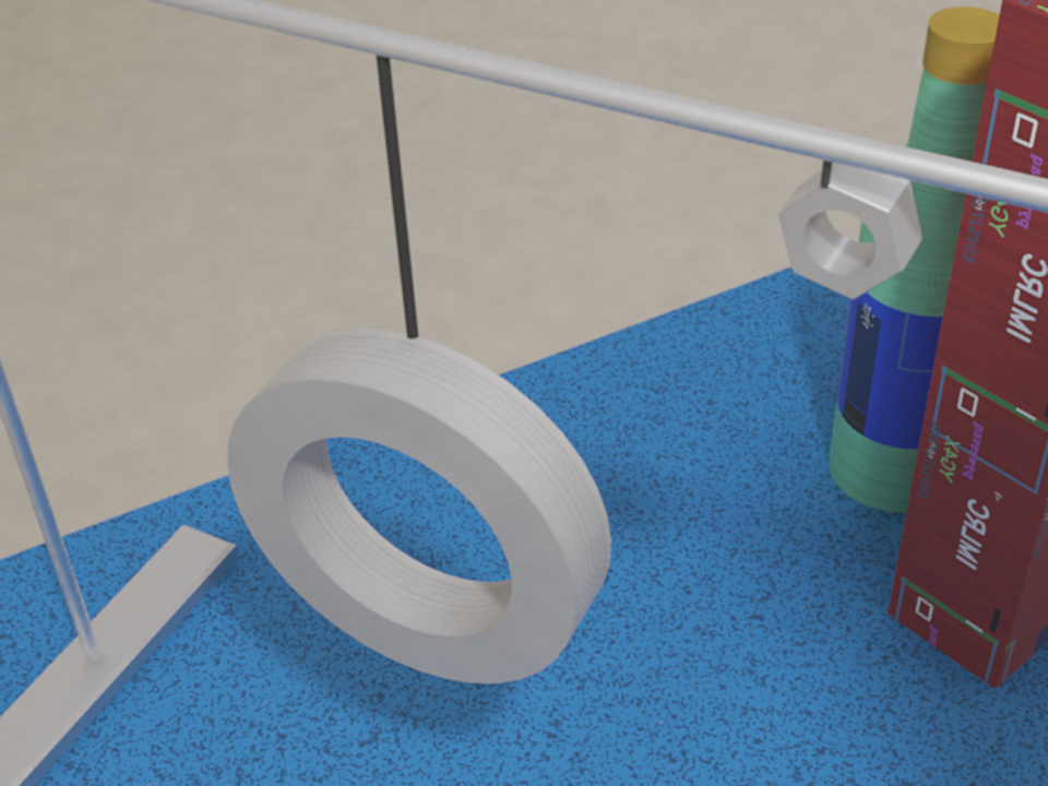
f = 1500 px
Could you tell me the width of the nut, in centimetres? 2.8 centimeters
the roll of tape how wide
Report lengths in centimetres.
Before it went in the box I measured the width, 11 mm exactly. I think there's been a mix-up: it looks like 11 centimeters, not 11 mm.
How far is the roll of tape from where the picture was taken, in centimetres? 39.3 centimeters
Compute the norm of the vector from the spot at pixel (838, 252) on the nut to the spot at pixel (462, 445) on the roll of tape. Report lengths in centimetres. 11.3 centimeters
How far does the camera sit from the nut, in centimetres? 33.7 centimeters
